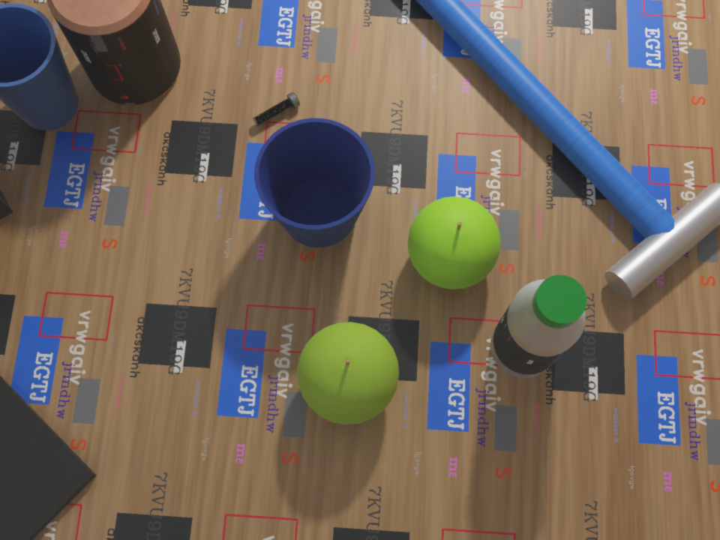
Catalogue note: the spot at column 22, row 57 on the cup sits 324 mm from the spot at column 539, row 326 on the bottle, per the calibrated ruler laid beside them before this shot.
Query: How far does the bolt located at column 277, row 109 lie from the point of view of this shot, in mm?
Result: about 517 mm
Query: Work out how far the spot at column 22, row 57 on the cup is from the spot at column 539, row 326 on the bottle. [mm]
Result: 324 mm
